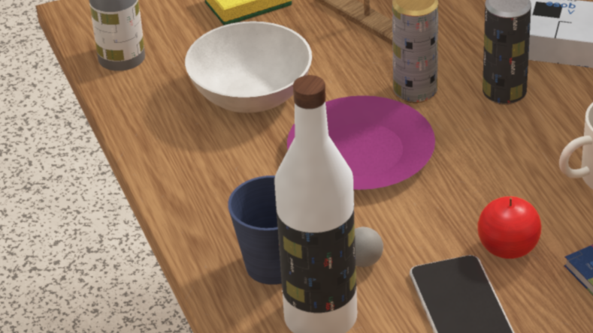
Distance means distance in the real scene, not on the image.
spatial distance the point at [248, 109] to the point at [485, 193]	1 ft
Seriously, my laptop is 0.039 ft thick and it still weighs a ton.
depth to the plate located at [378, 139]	7 ft
